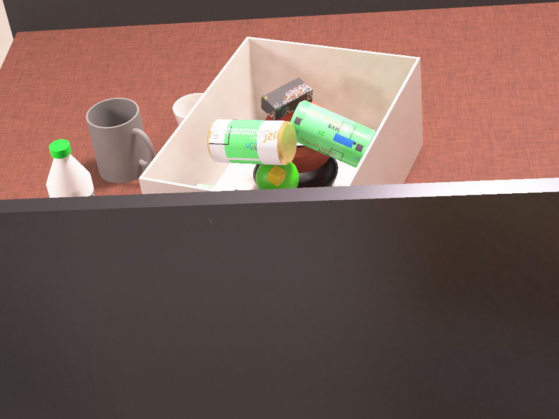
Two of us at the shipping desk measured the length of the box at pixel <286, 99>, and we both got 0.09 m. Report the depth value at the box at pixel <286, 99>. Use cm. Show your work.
Physical span = 9.0 cm (given)
Endpoints: (264, 110), (310, 87)
Apparent span = sqrt((310 - 264)^2 + (110 - 87)^2) = 51 px
Focal length ≈ 1200 px
Depth = focal length * physical span / apparent span = 1200 * 9.0 / 51 = 211.8 cm
